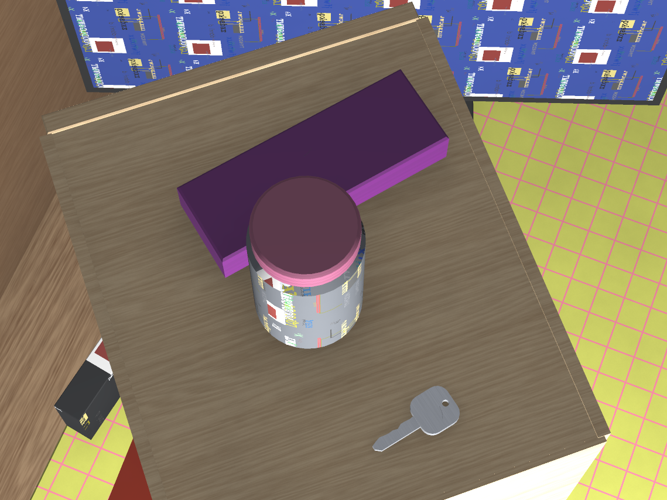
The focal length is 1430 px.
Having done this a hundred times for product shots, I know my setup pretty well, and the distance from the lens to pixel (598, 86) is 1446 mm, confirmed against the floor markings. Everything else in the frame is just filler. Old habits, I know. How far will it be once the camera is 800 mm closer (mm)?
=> That comes to 646 mm.
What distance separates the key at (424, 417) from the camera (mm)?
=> It's 807 mm away.
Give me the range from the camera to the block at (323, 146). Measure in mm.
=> 845 mm.
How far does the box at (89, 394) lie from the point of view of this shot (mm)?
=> That's 1364 mm.
